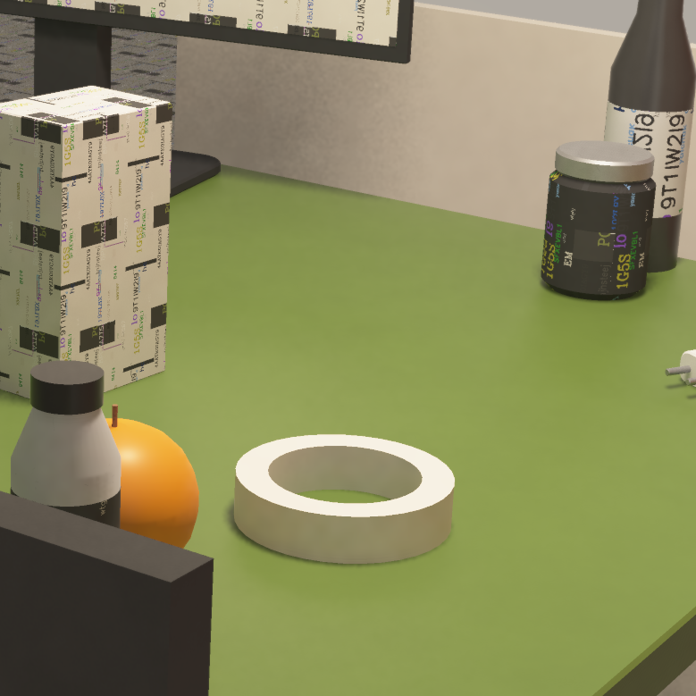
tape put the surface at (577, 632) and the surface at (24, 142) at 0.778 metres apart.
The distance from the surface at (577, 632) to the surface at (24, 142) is 0.778 metres.
